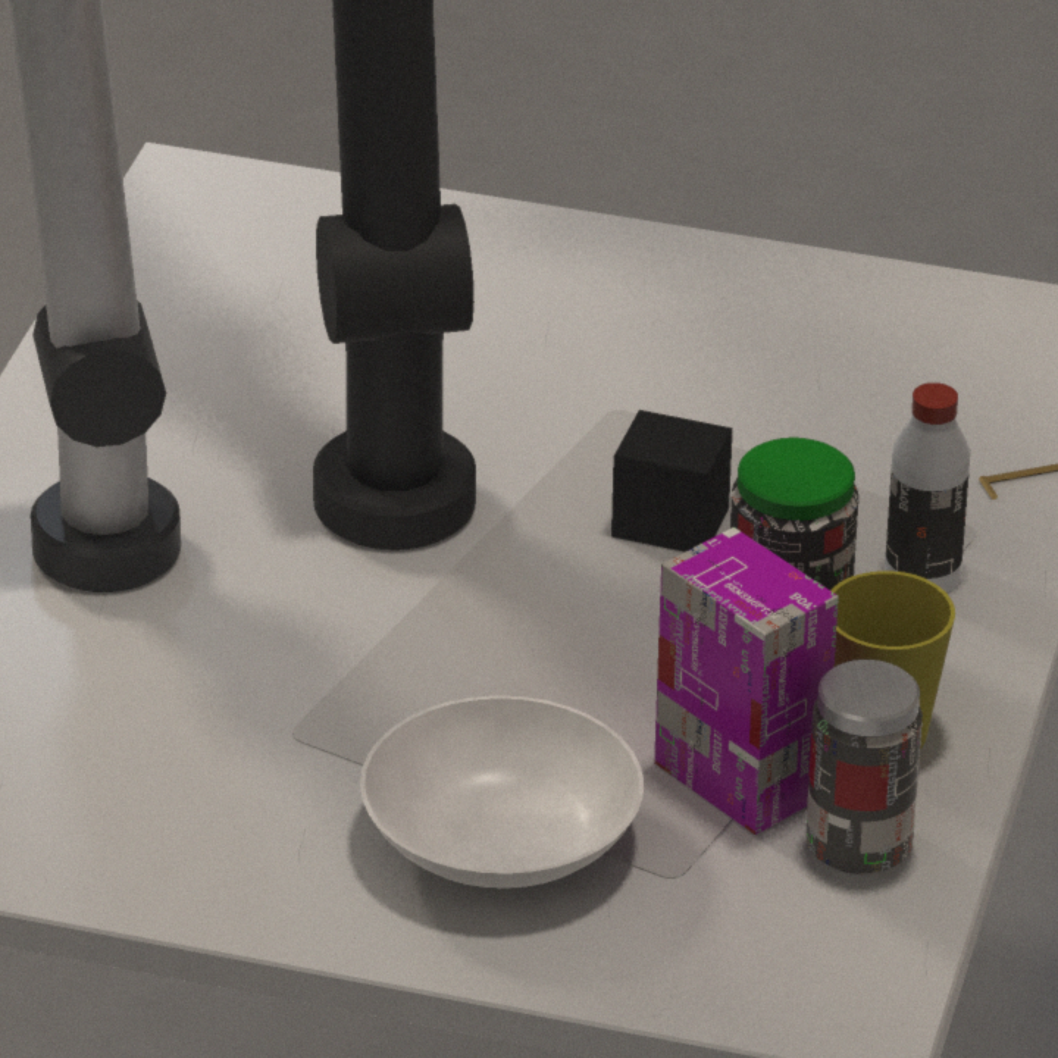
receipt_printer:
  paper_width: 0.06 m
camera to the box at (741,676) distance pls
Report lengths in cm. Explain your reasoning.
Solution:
Real size ≈ 18.1 cm
Edges: (740, 824), (750, 539)
Size in the image = √((750 - 740)² + (824 - 539)²) = 285 px
Focal length ≈ 5260 px
Depth = focal length × real size / size in the image = 5260 × 18.1 / 285 = 334.1 cm
